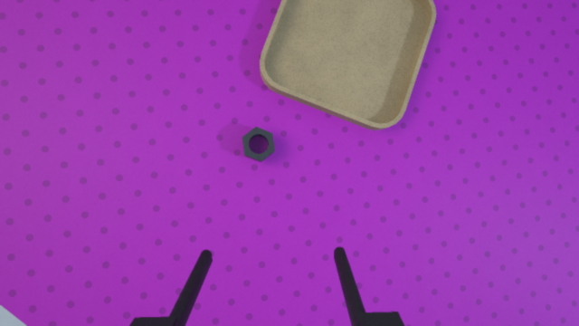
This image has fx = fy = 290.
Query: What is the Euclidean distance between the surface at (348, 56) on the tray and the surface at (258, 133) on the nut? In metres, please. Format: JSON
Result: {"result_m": 0.167}
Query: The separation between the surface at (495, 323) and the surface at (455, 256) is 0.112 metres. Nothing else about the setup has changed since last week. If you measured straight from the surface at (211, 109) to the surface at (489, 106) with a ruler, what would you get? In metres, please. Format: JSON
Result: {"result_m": 0.407}
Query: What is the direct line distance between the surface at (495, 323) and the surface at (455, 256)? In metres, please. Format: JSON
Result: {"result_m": 0.112}
